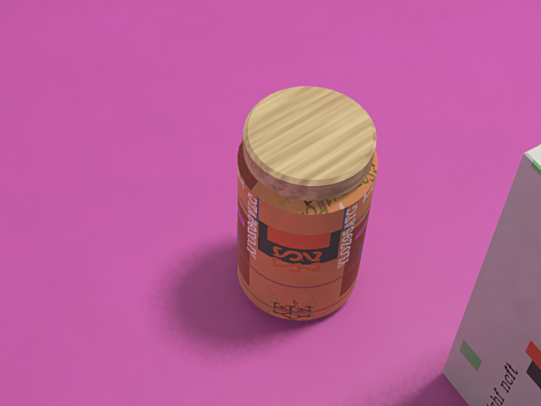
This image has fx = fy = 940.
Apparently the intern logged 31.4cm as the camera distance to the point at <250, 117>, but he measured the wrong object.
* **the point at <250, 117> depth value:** 44.7cm.
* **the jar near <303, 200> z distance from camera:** 43.7cm.
